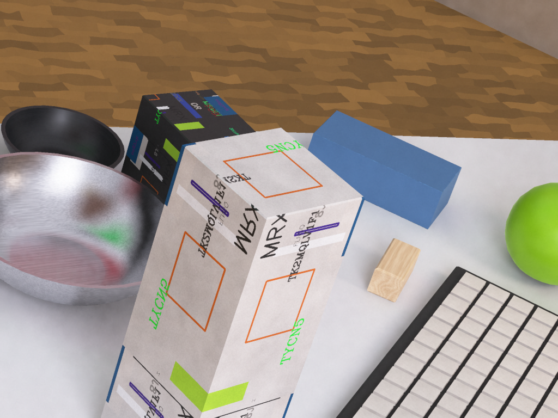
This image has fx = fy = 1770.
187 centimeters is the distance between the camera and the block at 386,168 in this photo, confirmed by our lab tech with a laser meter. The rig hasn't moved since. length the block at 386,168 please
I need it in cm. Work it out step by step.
Depth ≈ 187.0 cm, as given
Endpoints: (312, 137), (448, 200)
Size in pixels = sqrt((448 - 312)^2 + (200 - 137)^2) = 150 px
Real size = depth * size in pixels / focal length = 187.0 * 150 / 1770 = 15.8 cm
